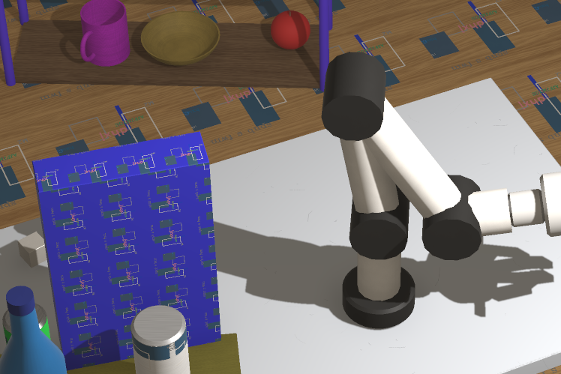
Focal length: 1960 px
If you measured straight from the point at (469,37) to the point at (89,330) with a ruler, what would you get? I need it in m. 1.77 metres.
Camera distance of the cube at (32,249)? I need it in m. 2.58 metres.
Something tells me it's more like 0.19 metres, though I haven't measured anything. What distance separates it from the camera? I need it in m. 2.58 metres.
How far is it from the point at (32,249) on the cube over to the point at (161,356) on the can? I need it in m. 0.32 metres.
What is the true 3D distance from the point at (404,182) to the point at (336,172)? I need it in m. 0.39 metres.
